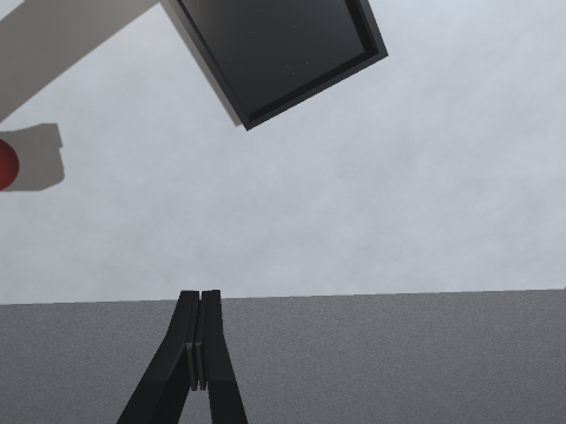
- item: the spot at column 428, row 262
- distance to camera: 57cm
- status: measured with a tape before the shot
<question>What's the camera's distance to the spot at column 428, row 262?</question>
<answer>57cm</answer>
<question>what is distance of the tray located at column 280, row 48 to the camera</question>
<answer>40.7cm</answer>
